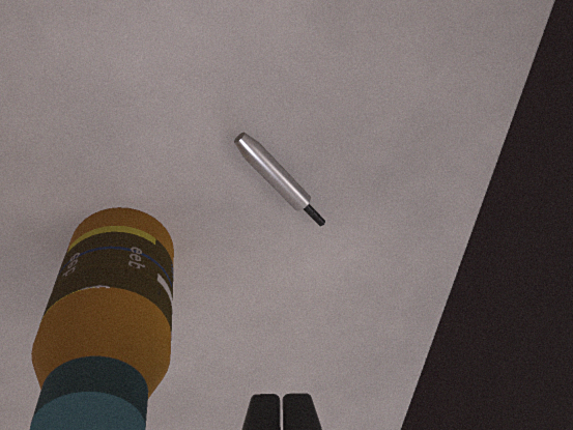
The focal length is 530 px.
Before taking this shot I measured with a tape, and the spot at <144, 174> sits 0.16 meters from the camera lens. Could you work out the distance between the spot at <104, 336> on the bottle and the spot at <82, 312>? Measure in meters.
0.008 meters
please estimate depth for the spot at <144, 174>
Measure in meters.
0.16 meters
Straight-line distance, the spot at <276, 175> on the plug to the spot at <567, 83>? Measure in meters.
0.479 meters
